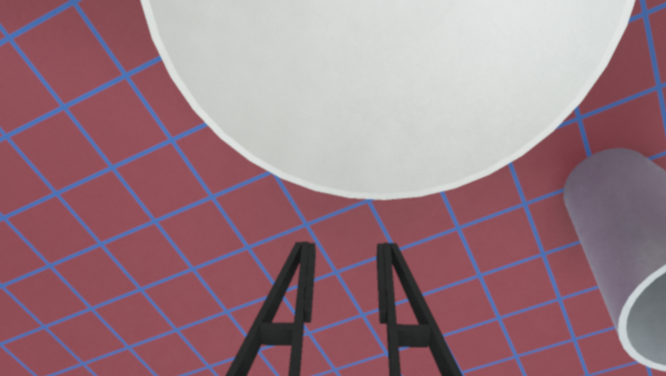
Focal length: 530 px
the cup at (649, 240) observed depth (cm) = 20.9
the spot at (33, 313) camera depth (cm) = 35.1
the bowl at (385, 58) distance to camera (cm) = 25.1
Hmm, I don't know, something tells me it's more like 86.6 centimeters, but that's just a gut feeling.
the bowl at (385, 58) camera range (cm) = 25.1
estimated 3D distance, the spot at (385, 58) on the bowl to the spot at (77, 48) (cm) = 14.8
